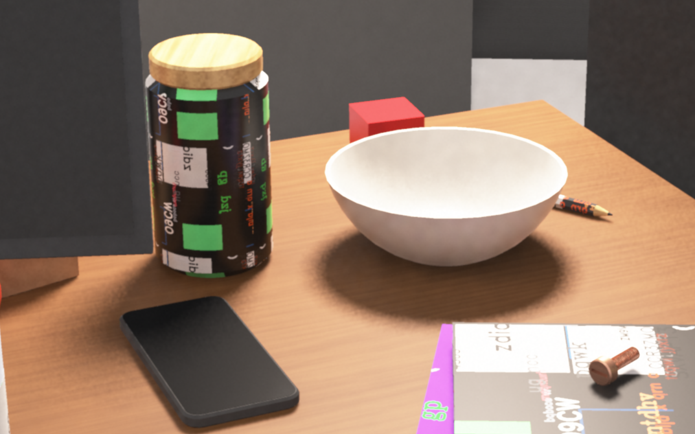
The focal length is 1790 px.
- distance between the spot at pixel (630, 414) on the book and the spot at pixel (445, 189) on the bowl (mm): 351
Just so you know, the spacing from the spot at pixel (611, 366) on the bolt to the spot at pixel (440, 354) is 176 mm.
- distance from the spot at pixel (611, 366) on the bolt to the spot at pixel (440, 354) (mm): 176
